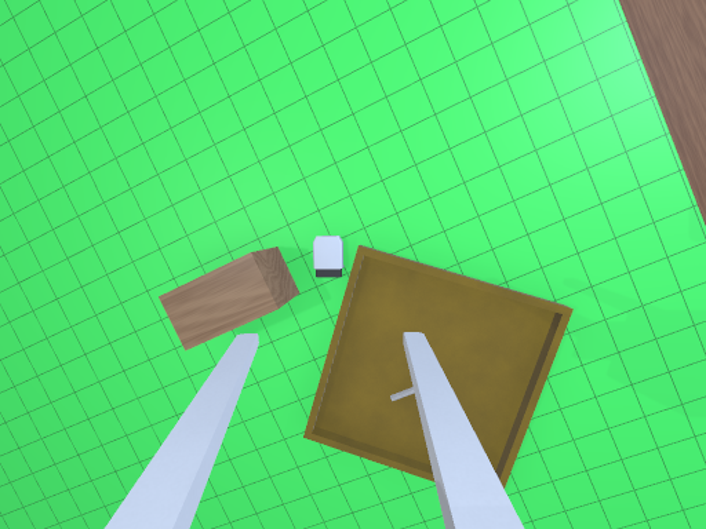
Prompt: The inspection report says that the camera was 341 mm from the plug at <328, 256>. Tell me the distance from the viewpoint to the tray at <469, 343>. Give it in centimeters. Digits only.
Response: 34.4

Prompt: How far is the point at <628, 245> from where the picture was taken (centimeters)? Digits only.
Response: 32.2

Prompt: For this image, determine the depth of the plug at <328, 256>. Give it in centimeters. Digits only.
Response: 34.1

